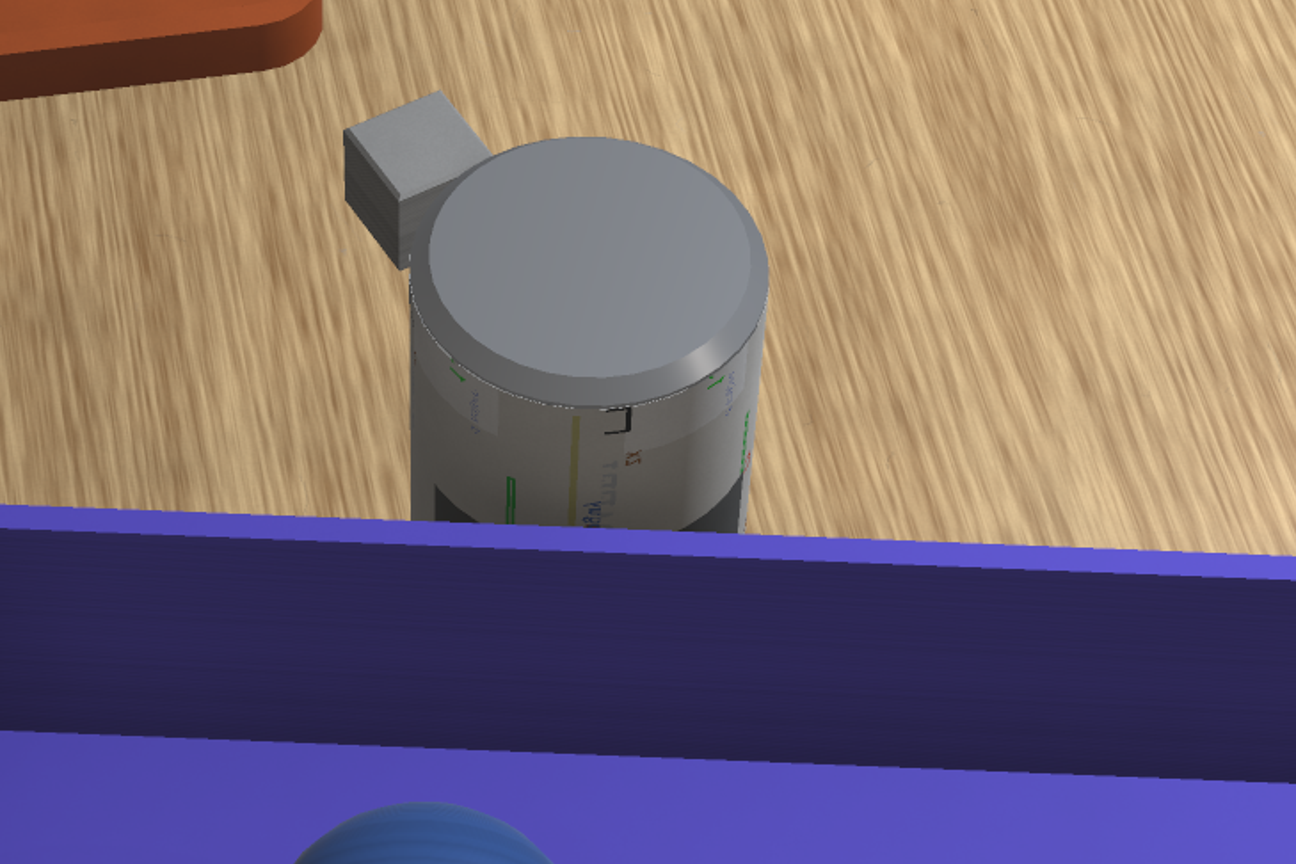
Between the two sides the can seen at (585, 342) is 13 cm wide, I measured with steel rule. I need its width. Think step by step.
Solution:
Actual span: about 13.0 cm (your figure)
Answer: 13.0 cm
